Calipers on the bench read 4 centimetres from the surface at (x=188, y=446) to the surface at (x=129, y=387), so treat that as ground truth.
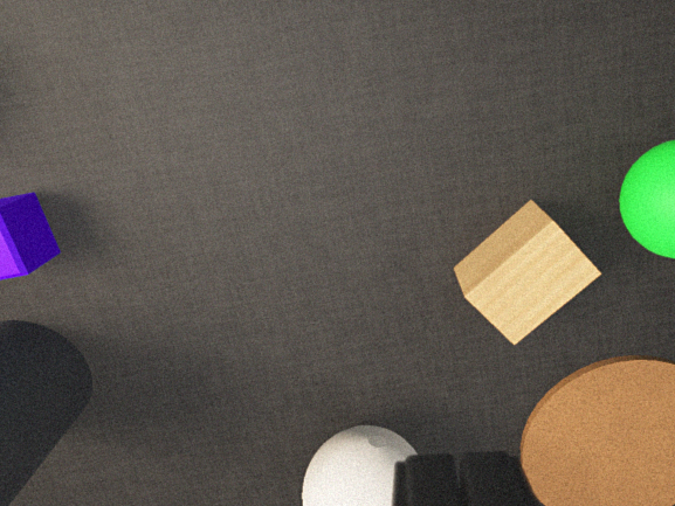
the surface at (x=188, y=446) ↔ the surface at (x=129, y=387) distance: 4 centimetres
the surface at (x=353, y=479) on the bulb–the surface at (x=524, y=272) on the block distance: 10 centimetres
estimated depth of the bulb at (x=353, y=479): 21 centimetres
